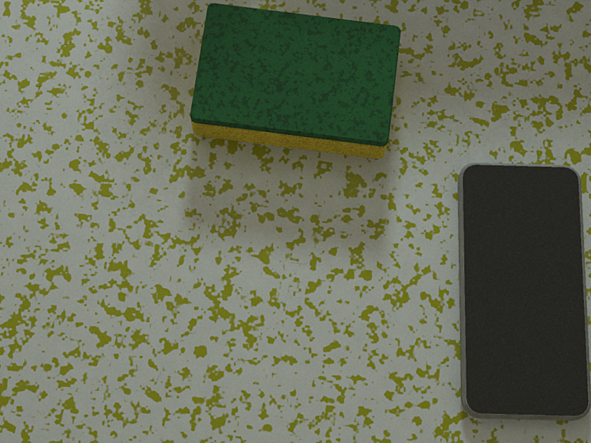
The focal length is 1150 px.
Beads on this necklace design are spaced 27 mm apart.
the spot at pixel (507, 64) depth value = 692 mm.
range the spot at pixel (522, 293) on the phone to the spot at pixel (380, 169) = 109 mm.
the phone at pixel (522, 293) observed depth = 646 mm.
